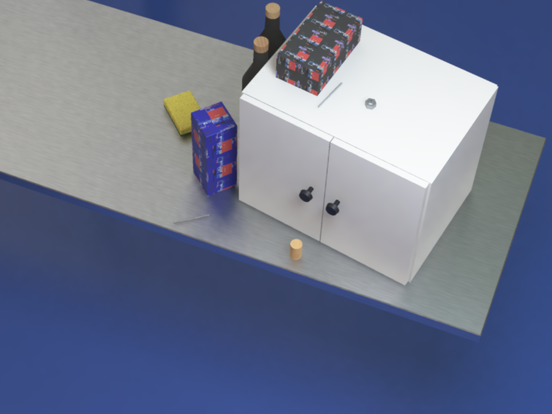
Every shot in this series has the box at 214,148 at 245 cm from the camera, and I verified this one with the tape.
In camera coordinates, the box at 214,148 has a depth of 245 cm.
